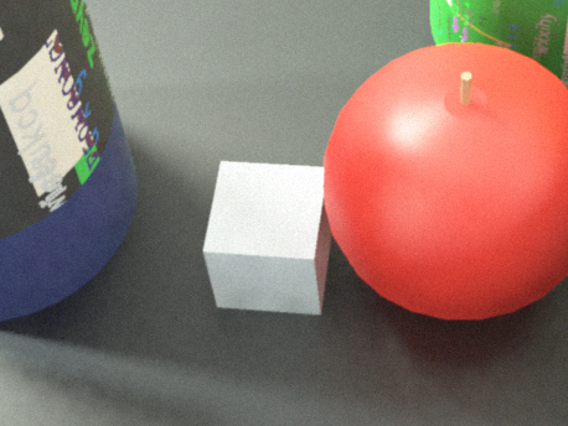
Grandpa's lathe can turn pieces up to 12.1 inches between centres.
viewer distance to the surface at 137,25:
18 inches
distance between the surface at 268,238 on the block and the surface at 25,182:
2.7 inches
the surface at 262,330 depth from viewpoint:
15.2 inches
